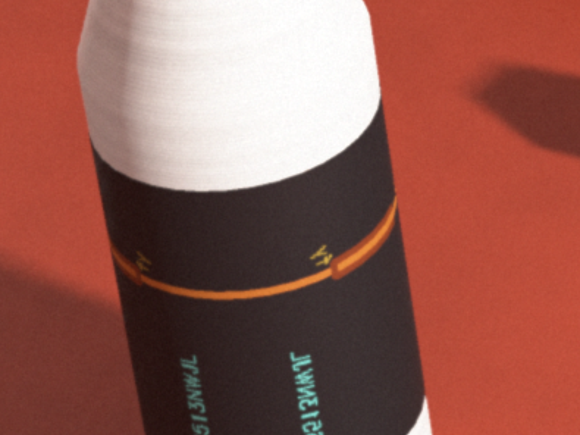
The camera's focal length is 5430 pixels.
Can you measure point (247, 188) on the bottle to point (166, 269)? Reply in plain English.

The vector from point (247, 188) on the bottle to point (166, 269) has a length of 2 centimeters.

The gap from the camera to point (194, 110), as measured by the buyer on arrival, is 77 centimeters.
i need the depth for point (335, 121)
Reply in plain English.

Point (335, 121) has a depth from the camera of 77.8 centimeters.

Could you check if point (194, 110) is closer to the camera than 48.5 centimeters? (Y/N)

N.

